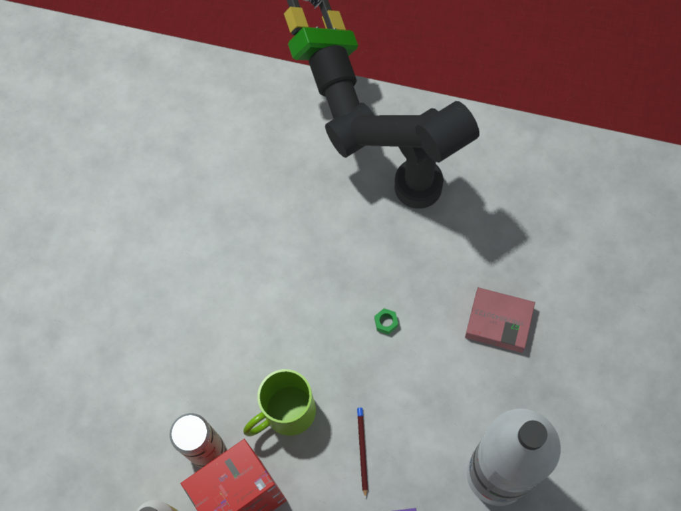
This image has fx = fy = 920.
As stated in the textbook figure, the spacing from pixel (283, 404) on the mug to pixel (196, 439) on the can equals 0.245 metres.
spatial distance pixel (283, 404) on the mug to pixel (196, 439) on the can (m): 0.245
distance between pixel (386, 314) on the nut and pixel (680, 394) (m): 0.602
